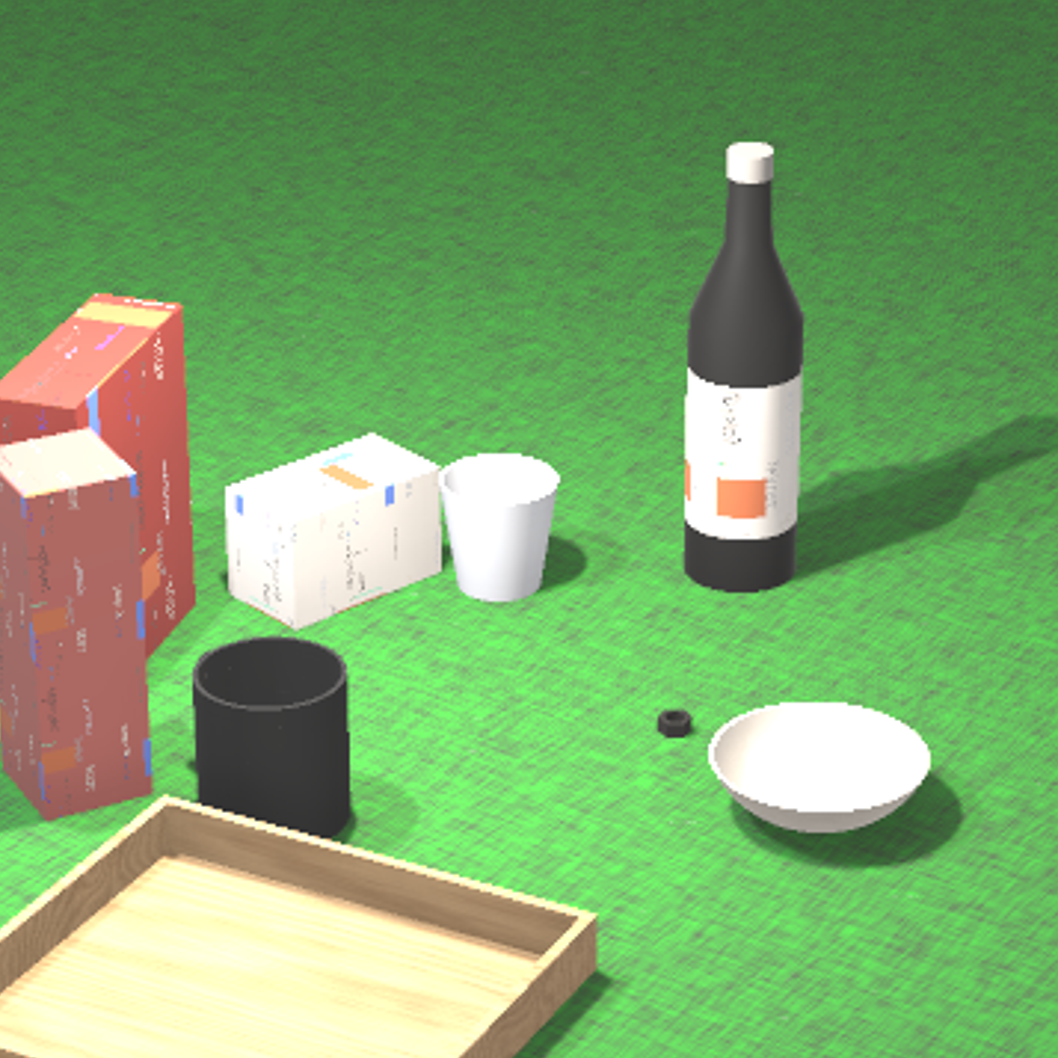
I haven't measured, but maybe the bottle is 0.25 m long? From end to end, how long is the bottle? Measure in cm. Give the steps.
Distance from the camera ≈ 254.0 cm
Edges: (739, 591), (750, 144)
Apparent span = √((750 - 739)² + (591 - 144)²) = 447 px
Focal length ≈ 3880 px
Real span = distance from the camera · apparent span / focal length = 254.0 · 447 / 3880 = 29.3 cm
